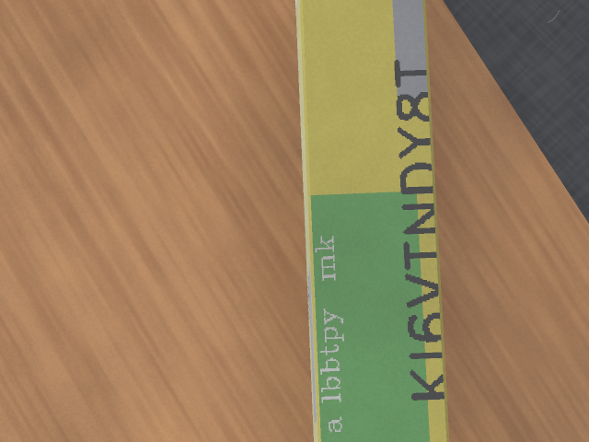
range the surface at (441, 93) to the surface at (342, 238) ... 12 cm
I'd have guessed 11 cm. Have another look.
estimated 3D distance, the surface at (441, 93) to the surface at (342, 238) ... 12 cm
